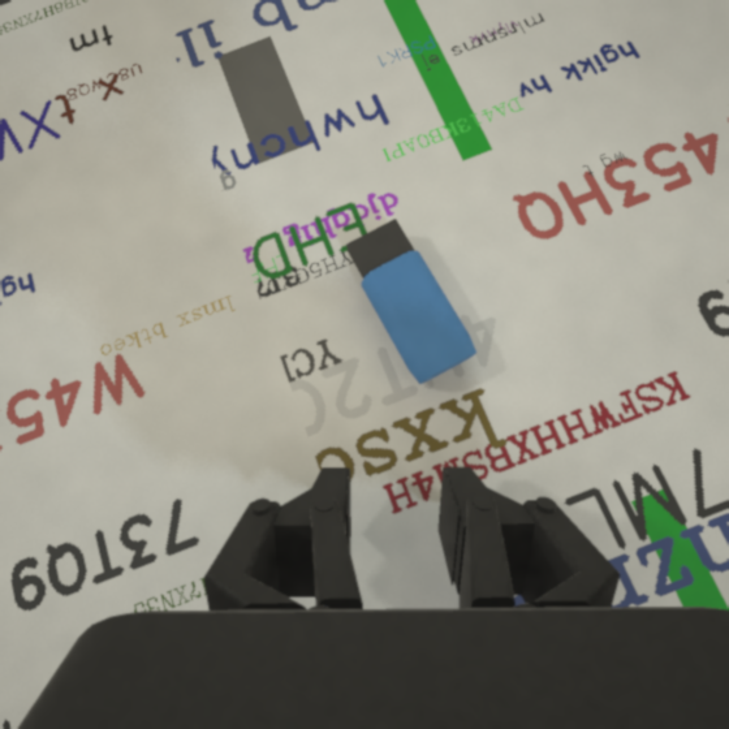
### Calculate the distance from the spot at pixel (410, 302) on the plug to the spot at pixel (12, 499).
153 mm

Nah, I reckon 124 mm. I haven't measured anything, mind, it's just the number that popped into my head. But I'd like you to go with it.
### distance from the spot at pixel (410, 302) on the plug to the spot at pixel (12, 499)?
153 mm

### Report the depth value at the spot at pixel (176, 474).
140 mm

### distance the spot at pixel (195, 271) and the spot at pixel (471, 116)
121 mm

